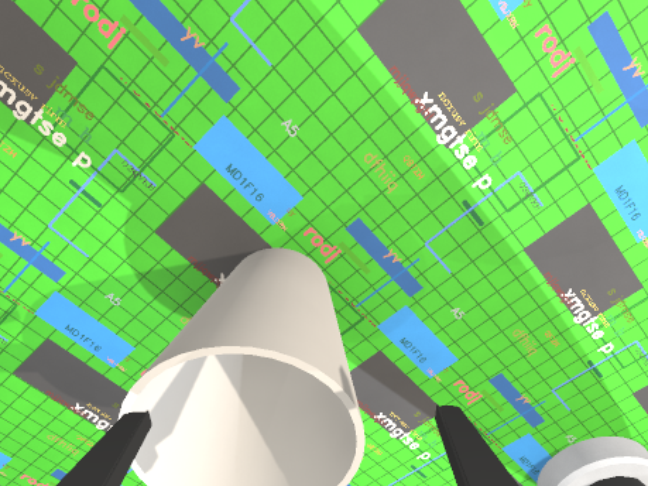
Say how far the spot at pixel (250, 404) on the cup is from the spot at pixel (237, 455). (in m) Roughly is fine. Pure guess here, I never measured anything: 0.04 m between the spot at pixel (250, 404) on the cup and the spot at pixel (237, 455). Close to 0.03 m.
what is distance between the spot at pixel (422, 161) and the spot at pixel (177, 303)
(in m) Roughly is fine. Straight line: 0.17 m.
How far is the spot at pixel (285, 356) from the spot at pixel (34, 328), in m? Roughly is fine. My estimate is 0.21 m.
